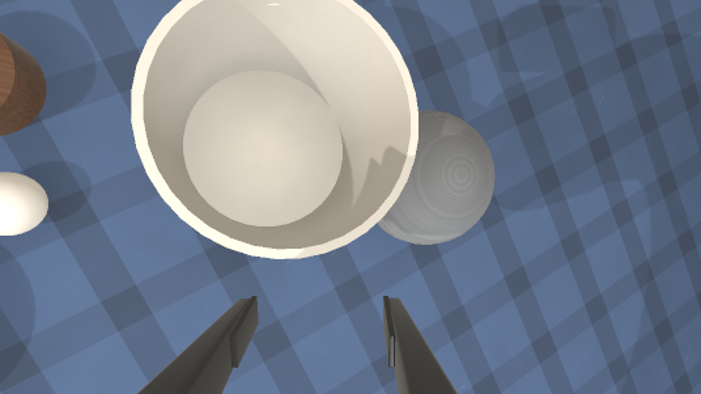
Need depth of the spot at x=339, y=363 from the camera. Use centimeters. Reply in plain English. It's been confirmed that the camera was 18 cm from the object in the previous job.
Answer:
The z-distance from the camera to the spot at x=339, y=363 is 22 cm.
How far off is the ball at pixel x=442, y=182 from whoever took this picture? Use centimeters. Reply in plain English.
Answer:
Seen from the camera, the ball at pixel x=442, y=182 lies at a depth of 16 cm.
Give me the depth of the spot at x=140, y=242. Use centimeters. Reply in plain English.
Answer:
Measured from the camera, the spot at x=140, y=242 is 19 cm away.
